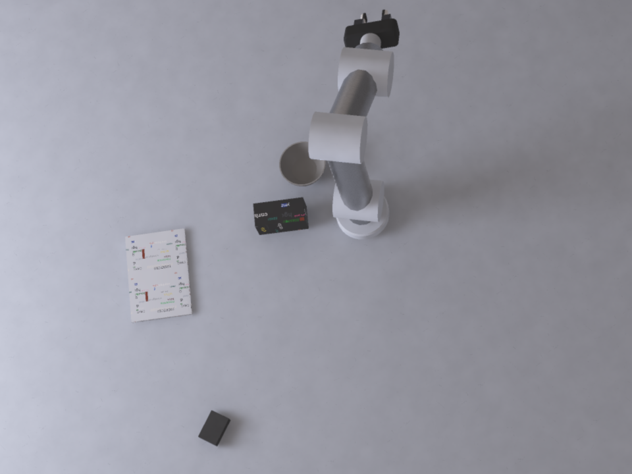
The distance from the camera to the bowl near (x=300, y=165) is 3.85 m.
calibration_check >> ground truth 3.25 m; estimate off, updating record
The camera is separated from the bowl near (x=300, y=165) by 3.25 m.
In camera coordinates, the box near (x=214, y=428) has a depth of 3.09 m.
